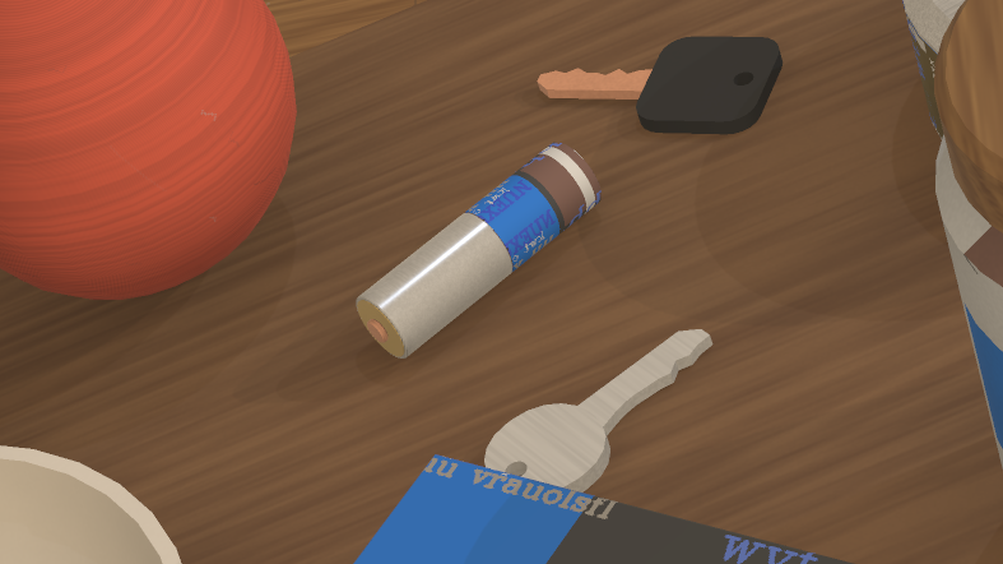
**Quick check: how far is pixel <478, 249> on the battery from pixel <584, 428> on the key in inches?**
Measured point to point, pixel <478, 249> on the battery and pixel <584, 428> on the key are 1.9 inches apart.

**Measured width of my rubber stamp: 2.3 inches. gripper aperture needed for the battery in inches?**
In reality, the battery is 0.5 inches wide.

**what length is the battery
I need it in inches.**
The span of the battery along its longest direction is 2.1 inches.

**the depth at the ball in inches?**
The ball has a depth from the camera of 22.9 inches.

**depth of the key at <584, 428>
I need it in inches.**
The camera sees the key at <584, 428> at a depth of 22.2 inches.

